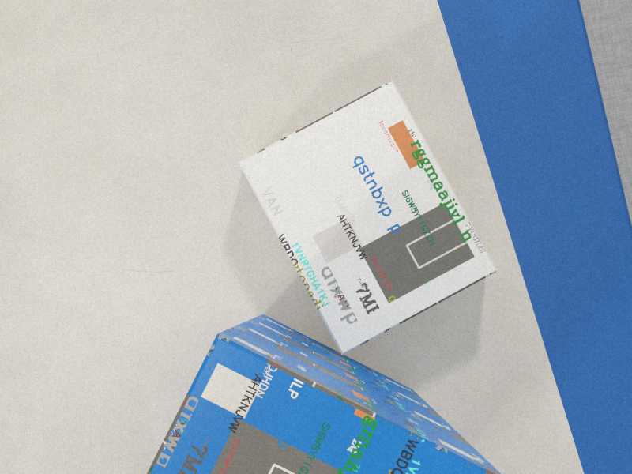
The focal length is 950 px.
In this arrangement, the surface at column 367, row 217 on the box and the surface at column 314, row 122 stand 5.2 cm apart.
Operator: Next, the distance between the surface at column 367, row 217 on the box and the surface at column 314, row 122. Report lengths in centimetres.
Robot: 5.2 cm
